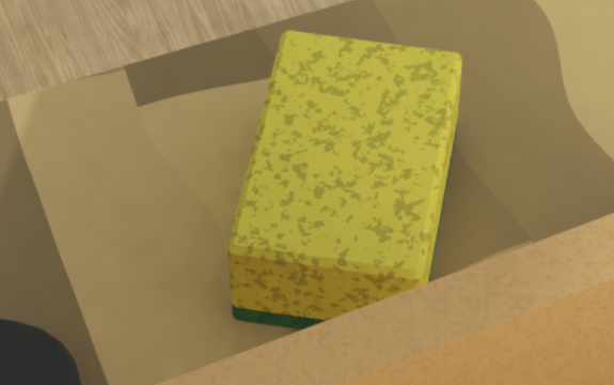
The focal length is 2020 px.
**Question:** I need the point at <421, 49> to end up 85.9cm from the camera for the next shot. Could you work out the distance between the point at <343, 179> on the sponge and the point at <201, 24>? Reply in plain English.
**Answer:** Straight-line distance, the point at <343, 179> on the sponge to the point at <201, 24>: 121.4cm.

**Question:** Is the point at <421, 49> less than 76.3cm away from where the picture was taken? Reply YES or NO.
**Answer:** YES.

